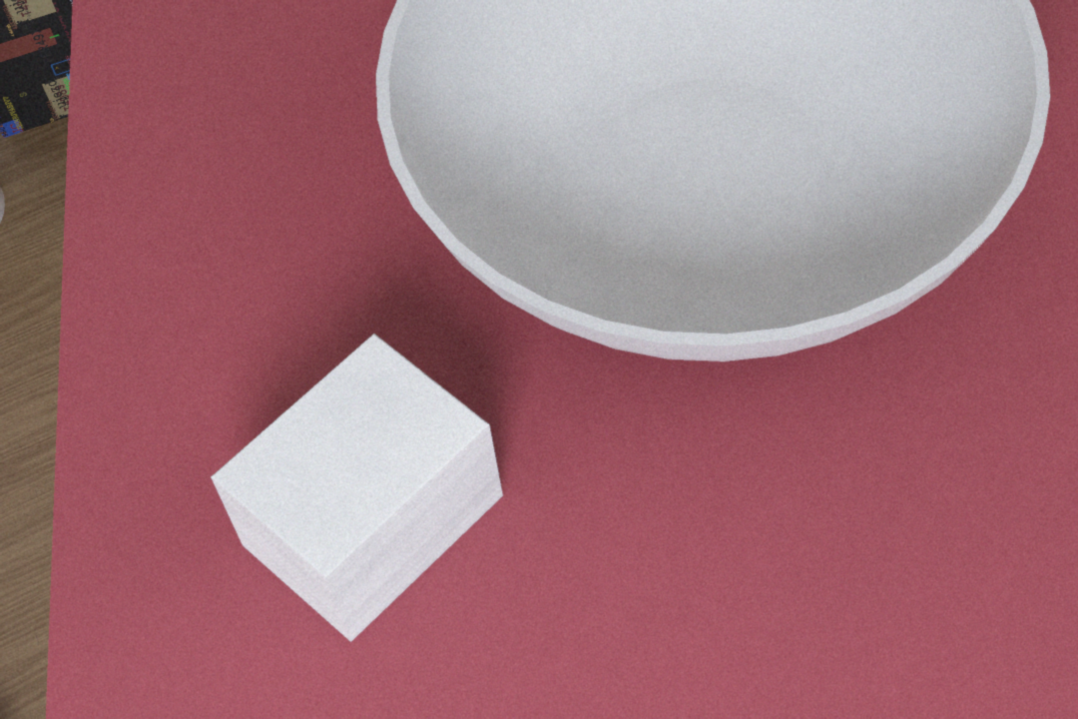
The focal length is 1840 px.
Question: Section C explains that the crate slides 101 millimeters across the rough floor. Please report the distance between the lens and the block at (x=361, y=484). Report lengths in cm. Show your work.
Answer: Actual size ≈ 5.6 cm
Endpoints: (270, 569), (451, 395)
Apparent size = sqrt((451 - 270)^2 + (569 - 395)^2) = 251 px
Distance = focal length * actual size / apparent size = 1840 * 5.6 / 251 = 41.1 cm
